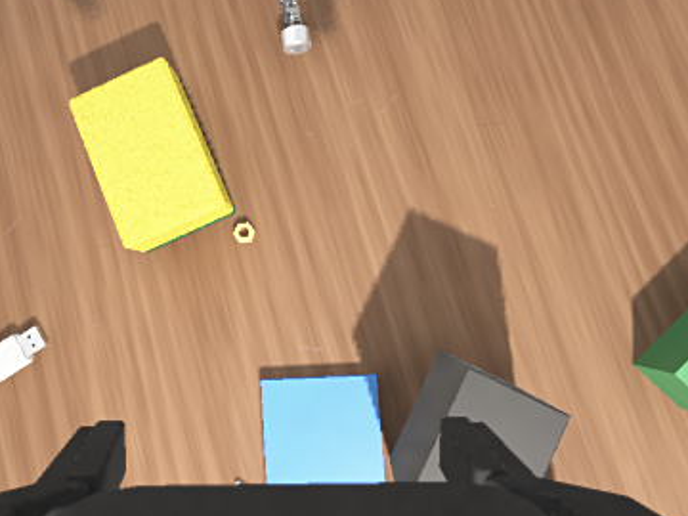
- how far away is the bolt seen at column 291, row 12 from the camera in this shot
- 32.5 centimeters
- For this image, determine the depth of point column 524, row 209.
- 32.9 centimeters
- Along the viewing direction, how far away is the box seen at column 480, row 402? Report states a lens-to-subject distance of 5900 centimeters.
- 5900 centimeters can't be right. It looks like about 24.3 centimeters.
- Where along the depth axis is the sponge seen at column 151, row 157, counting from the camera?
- 30 centimeters
